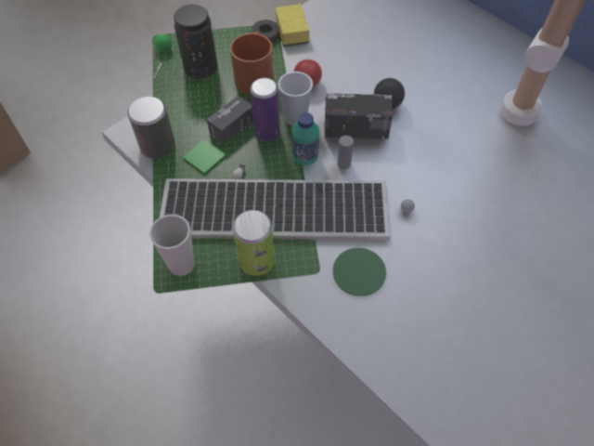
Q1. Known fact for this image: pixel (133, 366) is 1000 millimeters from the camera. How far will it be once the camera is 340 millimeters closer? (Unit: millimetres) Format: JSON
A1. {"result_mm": 660}

